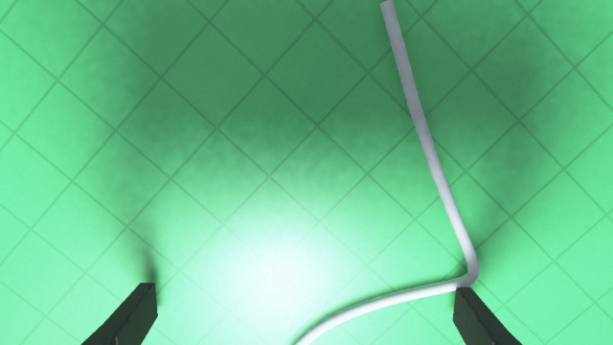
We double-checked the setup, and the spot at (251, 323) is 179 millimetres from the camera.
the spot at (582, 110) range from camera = 161 millimetres.
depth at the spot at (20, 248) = 171 millimetres.
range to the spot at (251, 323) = 179 millimetres.
